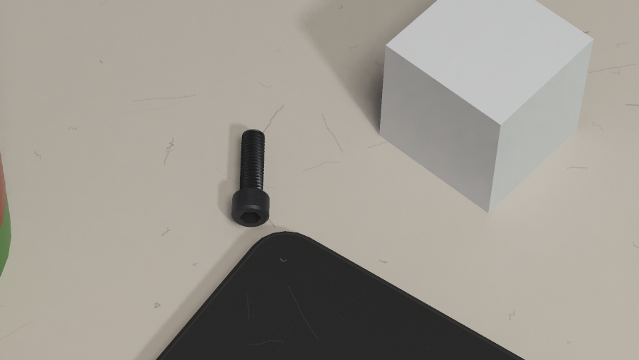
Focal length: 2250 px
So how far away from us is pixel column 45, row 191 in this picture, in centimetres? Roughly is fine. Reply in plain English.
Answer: It's about 56 centimeters away.
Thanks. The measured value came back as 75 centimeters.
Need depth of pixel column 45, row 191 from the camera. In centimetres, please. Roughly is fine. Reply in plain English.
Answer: It's 75 centimeters away.
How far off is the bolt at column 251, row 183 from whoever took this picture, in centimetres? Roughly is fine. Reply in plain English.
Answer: The depth is 74 centimeters.
